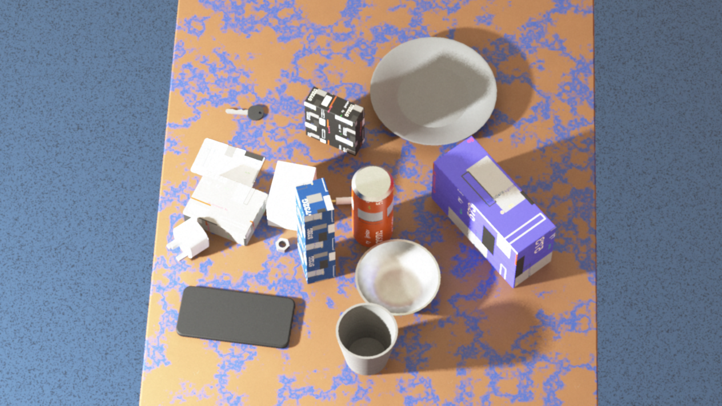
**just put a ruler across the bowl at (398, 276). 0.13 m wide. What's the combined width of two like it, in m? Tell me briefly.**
That would be 0.26m.

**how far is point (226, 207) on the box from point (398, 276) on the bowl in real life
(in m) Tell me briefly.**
0.29m

